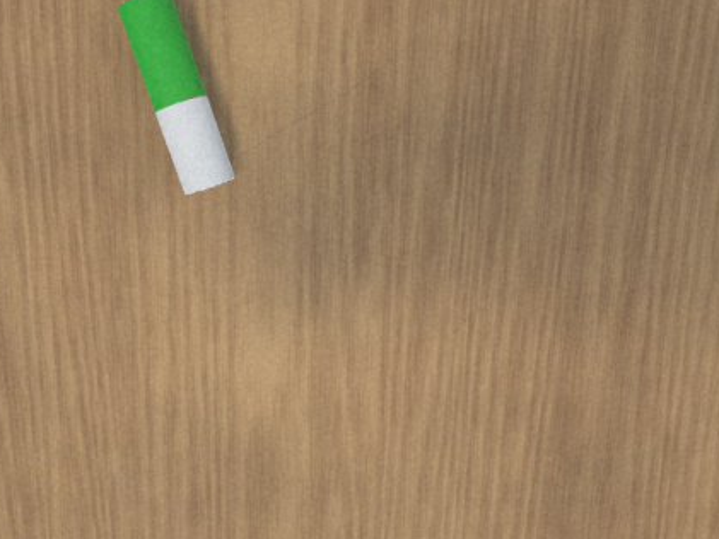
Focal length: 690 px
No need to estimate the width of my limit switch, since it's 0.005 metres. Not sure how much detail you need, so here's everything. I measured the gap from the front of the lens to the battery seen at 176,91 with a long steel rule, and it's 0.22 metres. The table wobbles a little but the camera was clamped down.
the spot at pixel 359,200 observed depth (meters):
0.249
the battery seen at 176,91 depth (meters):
0.22
